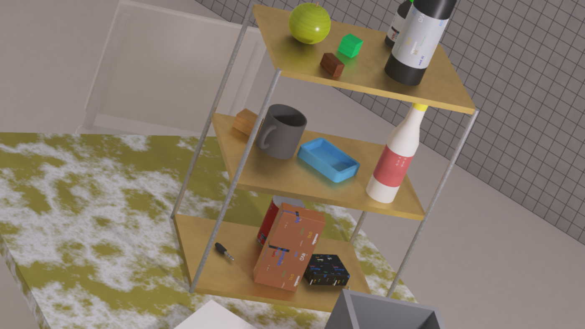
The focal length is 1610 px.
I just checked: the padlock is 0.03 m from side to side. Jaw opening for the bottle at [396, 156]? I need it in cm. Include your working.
Distance from the camera ~ 319.1 cm
Opposite edges: (385, 145), (412, 157)
Size in pixels = sqrt((412 - 385)**2 + (157 - 145)**2) = 30 px
True size = distance from the camera * size in pixels / focal length = 319.1 * 30 / 1610 = 5.9 cm
